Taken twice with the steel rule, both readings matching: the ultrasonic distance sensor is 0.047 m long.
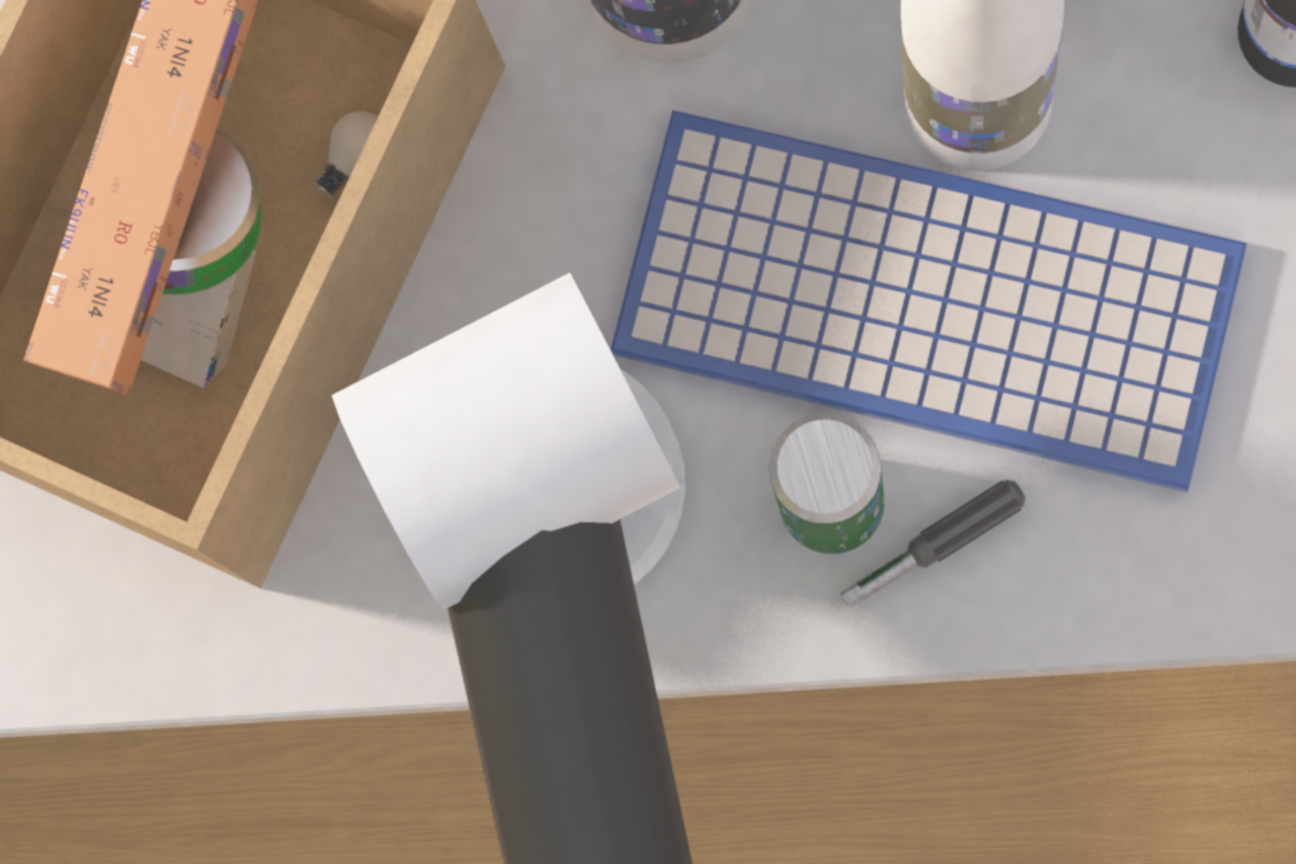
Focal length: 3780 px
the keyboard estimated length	0.3 m
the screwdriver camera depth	1.9 m
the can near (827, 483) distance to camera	1.79 m
